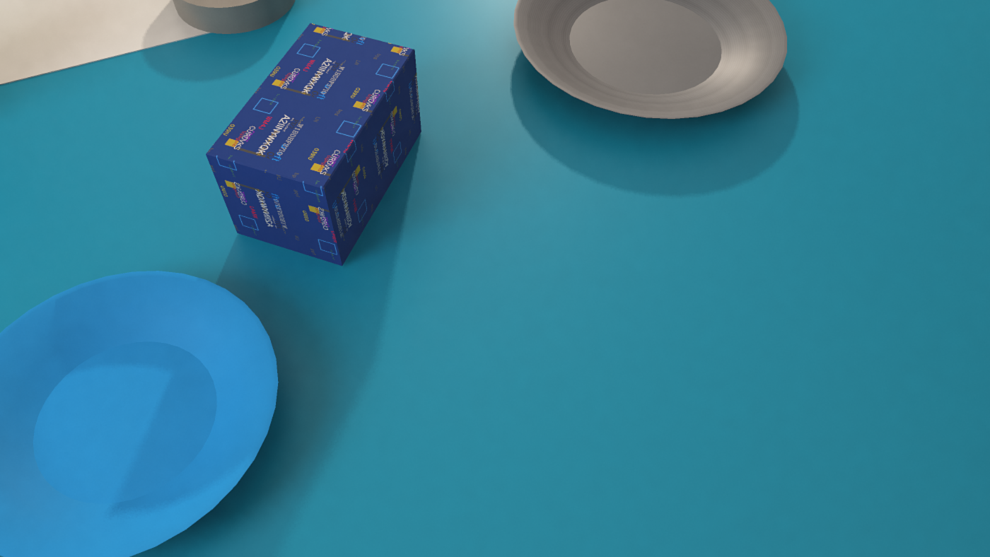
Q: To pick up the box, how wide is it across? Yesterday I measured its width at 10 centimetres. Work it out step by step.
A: True span = 10.0 cm (as stated)
No estimate is needed, so the answer is 10.0 cm.
